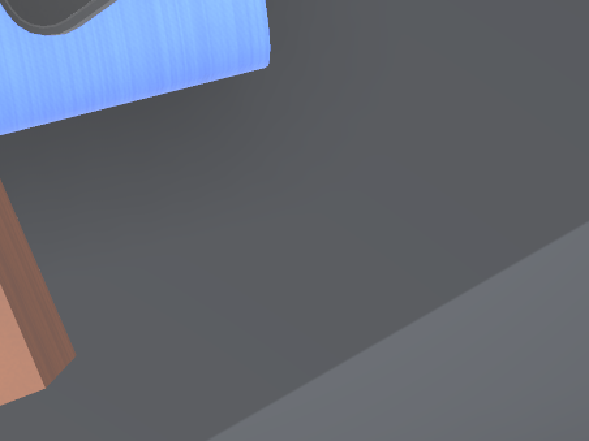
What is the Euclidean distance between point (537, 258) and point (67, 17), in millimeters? approximately 145 mm
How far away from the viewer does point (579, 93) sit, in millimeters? approximately 962 mm
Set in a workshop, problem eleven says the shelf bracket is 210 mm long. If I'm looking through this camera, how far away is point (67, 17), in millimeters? approximately 868 mm
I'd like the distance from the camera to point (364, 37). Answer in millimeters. approximately 962 mm
